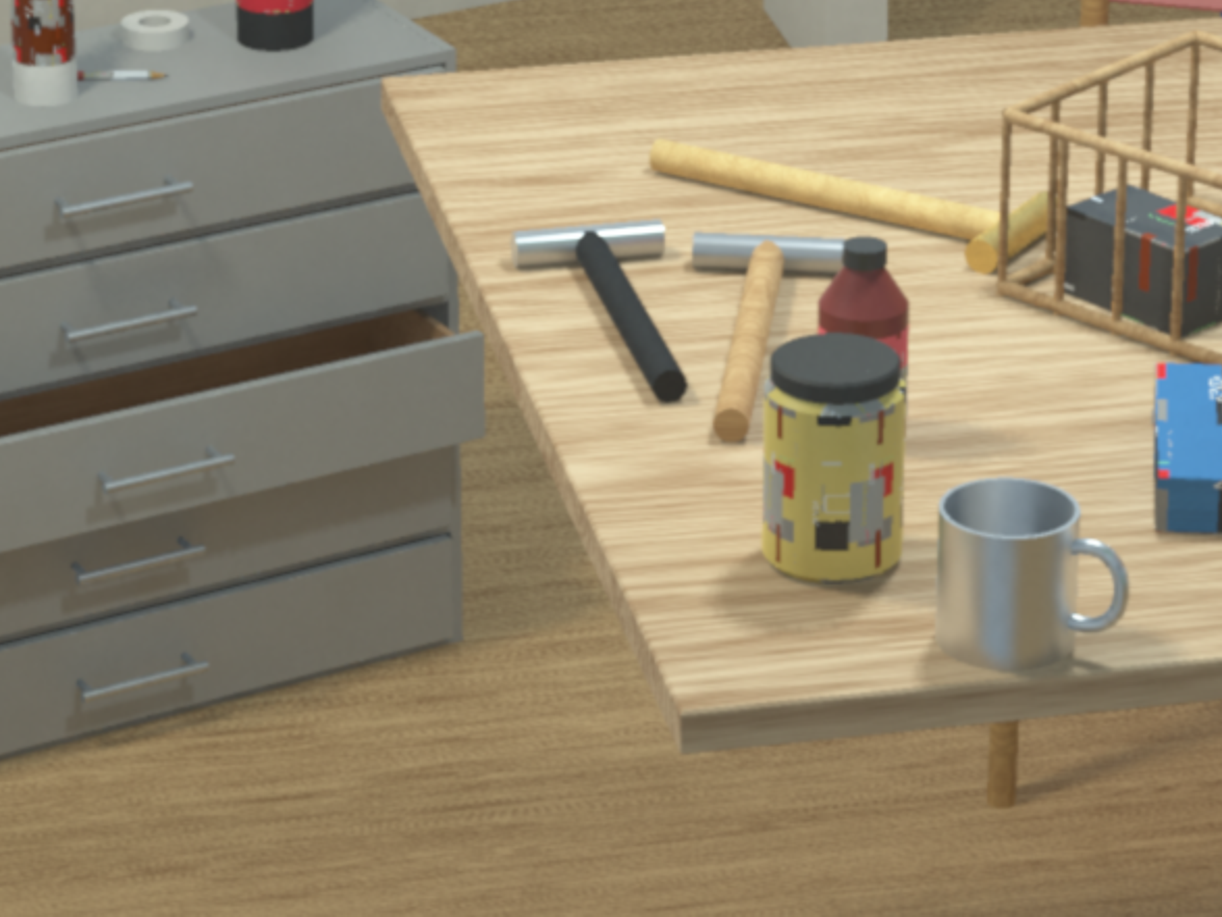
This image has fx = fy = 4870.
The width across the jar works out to 0.09 m.
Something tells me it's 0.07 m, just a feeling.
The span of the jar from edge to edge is 0.09 m.
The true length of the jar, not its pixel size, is 0.16 m.
